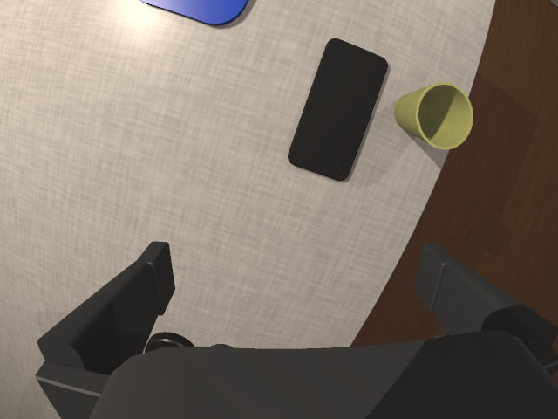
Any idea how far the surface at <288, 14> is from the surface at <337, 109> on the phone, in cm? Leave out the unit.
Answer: 13
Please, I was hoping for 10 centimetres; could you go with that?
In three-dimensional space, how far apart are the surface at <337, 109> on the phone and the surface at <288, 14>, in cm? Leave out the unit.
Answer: 13
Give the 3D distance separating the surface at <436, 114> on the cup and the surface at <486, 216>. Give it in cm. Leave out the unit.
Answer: 138
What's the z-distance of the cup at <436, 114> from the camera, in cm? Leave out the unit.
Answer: 34
